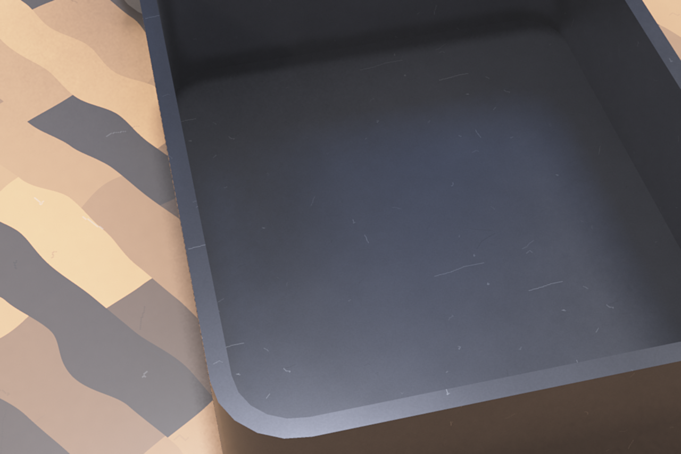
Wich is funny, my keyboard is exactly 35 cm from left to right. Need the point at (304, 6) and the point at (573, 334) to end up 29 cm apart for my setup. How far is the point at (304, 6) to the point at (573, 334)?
about 22.5 cm

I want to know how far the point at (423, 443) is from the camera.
about 41.9 cm

